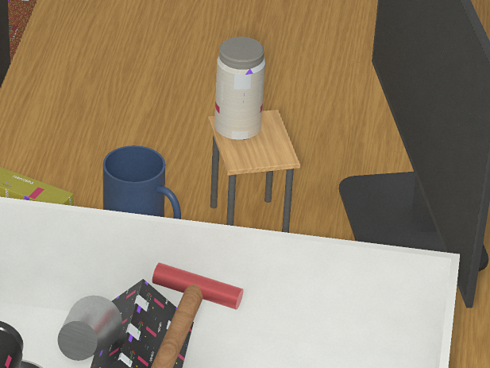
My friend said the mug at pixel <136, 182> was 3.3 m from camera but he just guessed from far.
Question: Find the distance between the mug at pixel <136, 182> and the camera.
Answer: Around 2.59 m

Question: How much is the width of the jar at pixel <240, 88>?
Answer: Around 0.06 m

